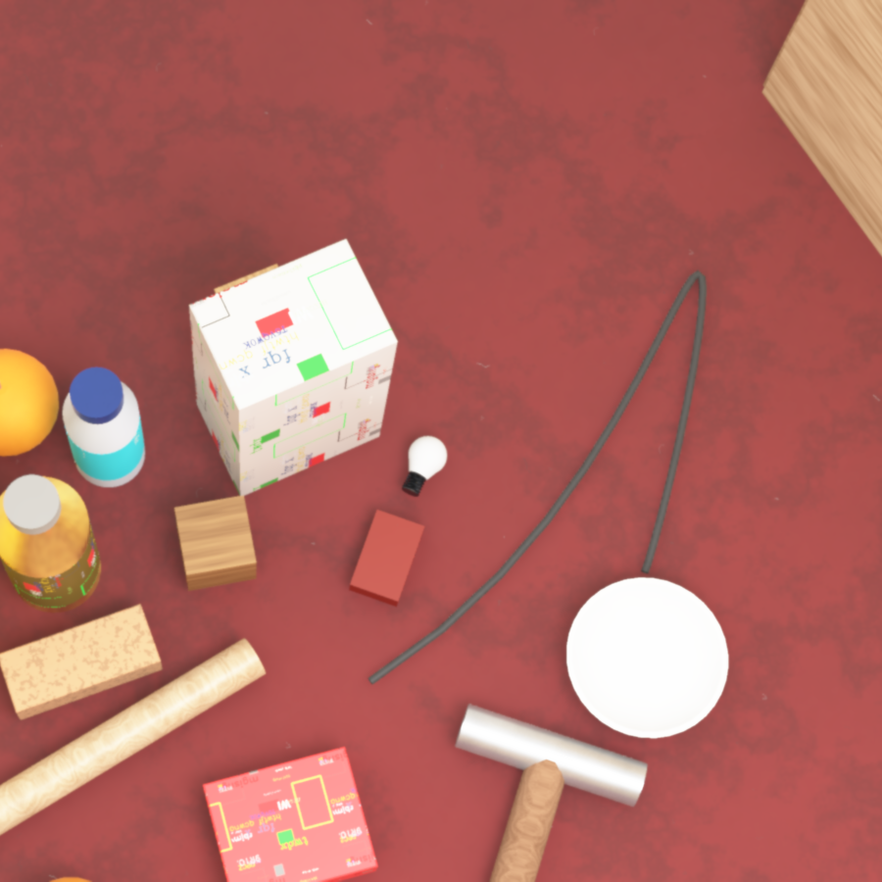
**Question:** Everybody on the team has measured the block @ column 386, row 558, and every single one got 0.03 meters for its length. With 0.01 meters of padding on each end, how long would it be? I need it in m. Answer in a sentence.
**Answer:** That would be 0.05 meters.

